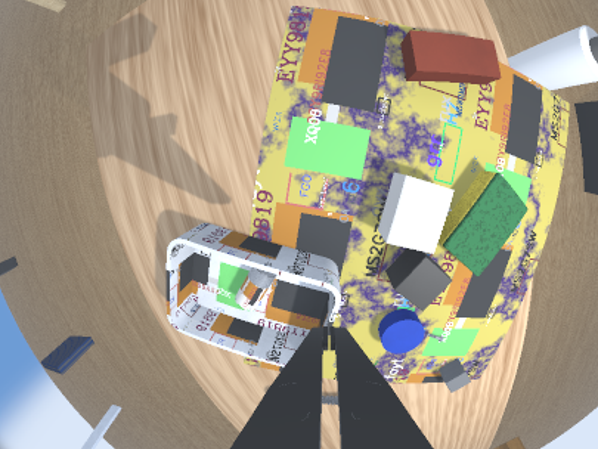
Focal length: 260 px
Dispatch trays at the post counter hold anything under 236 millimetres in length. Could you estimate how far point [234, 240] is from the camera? roughly 249 millimetres
